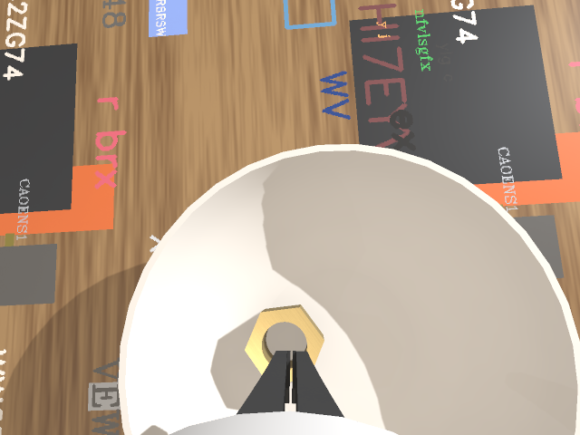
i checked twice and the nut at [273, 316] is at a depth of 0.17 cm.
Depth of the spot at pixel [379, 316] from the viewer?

Approximately 0.187 m

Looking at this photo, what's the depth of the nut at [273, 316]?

I think there's been a mix-up: it looks like 0.173 m, not 0.17 cm.

